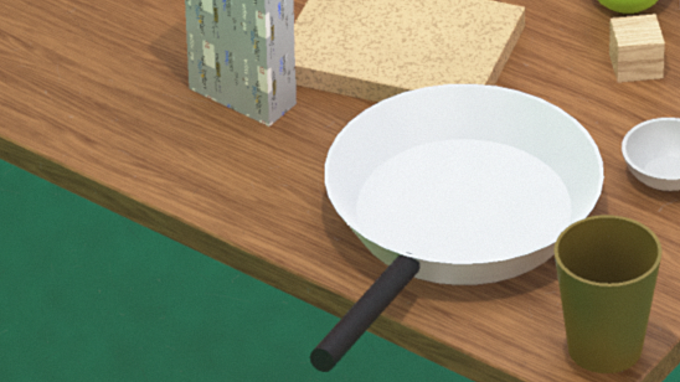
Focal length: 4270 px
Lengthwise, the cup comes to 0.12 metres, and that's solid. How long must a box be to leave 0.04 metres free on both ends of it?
0.2 metres
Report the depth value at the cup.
3.27 metres
